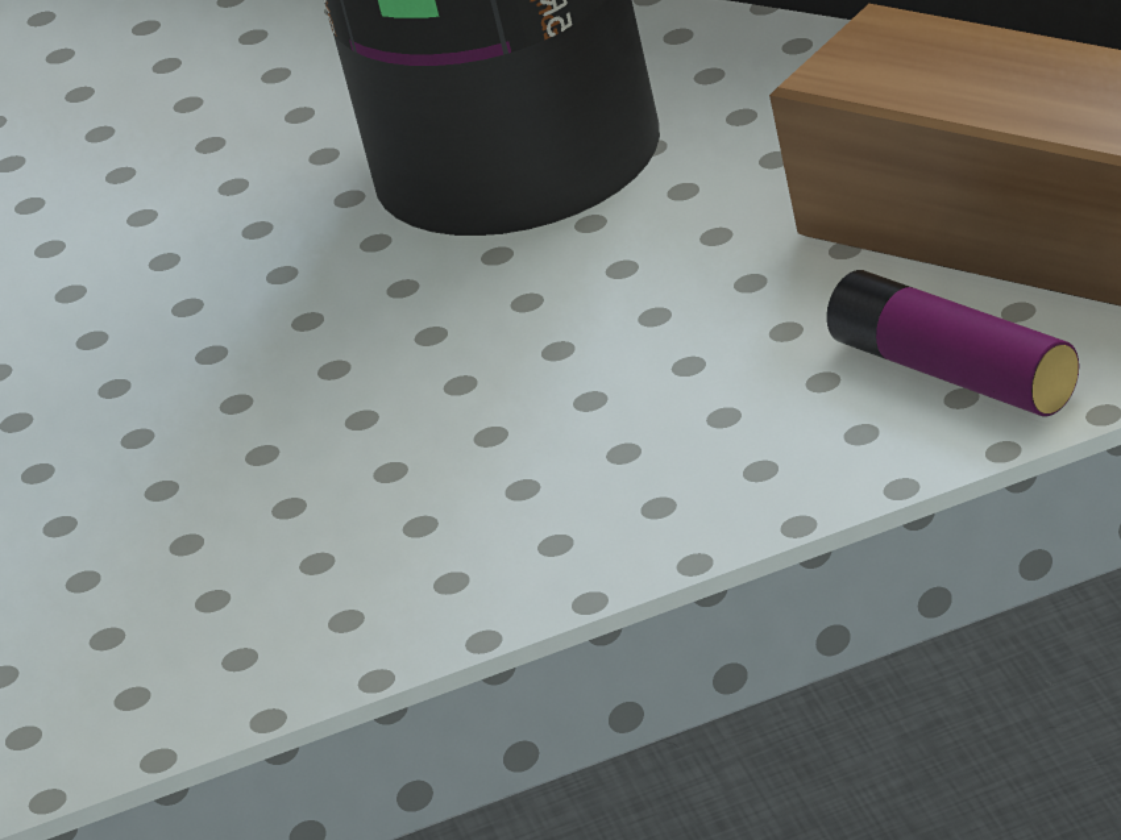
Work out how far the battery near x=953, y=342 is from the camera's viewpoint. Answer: ~31.2 in
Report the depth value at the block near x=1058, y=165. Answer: ~31.5 in
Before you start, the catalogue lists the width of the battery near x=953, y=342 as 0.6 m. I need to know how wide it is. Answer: That 0.6 m doesn't fit this picture. I'd estimate 0.6 in.
